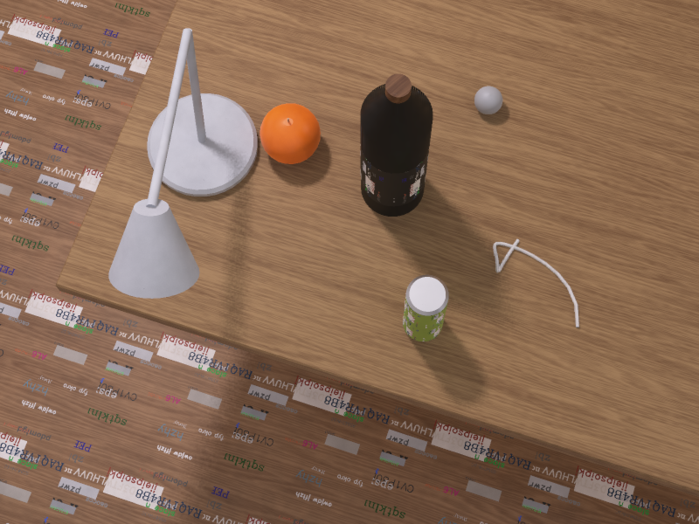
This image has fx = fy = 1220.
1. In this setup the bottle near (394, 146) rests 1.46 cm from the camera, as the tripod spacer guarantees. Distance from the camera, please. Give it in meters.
I think there's been a mix-up: it looks like 1.46 meters, not 1.46 cm.
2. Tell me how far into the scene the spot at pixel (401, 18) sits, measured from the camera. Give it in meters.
1.78 meters
